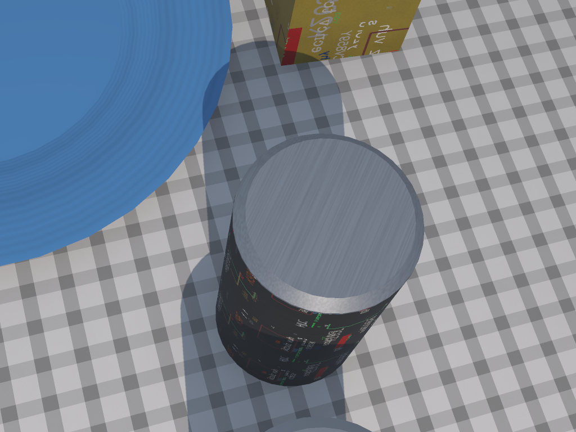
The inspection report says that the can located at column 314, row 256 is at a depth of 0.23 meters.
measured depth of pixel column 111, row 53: 0.35 meters
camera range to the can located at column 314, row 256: 0.23 meters
